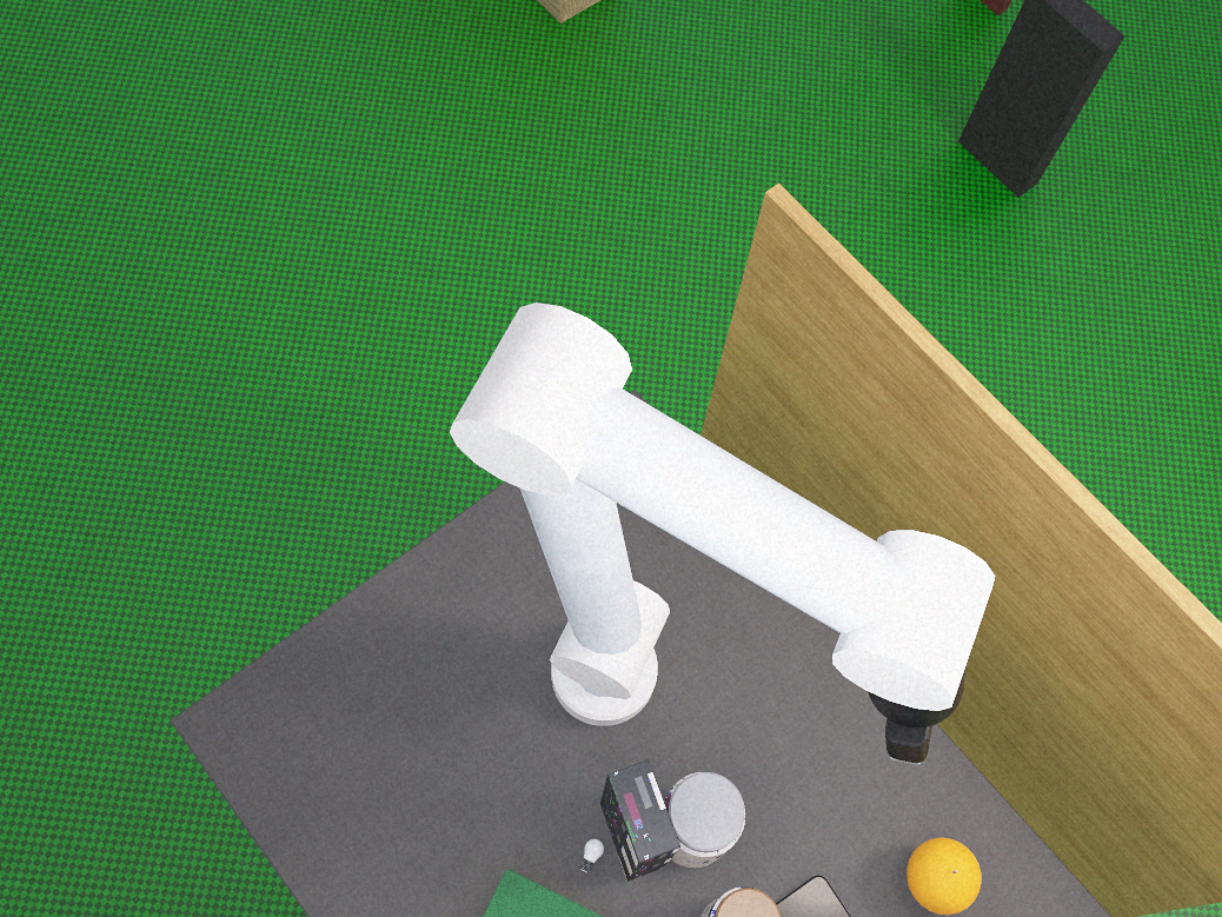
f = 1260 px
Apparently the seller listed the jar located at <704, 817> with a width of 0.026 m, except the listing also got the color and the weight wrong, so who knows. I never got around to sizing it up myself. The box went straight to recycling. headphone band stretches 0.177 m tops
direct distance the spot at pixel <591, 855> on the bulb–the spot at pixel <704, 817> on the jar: 0.15 m
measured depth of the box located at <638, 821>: 1.144 m
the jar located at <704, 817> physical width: 0.069 m
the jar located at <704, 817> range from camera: 1.203 m
